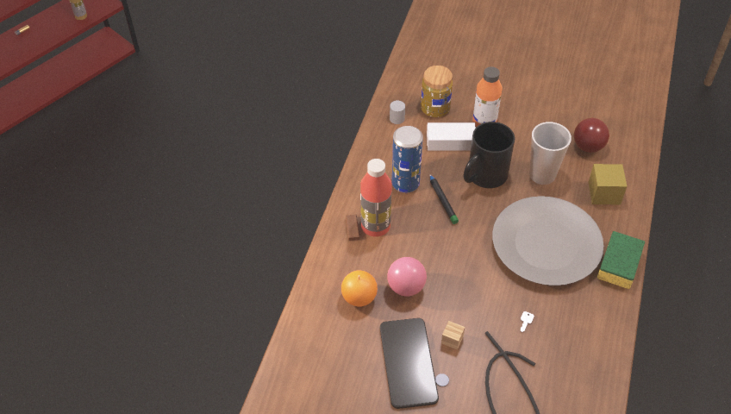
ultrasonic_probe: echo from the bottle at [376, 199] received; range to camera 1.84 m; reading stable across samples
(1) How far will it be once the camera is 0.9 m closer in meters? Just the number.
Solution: 0.94
